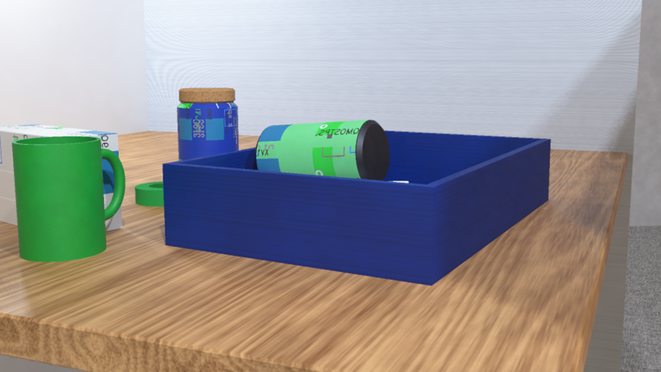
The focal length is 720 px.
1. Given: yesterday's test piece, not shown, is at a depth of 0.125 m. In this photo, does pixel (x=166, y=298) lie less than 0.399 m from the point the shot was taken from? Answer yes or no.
no
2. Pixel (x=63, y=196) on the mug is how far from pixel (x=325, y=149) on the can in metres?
0.231
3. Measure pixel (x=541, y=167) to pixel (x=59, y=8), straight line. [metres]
1.069
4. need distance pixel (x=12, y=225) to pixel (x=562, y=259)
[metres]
0.541
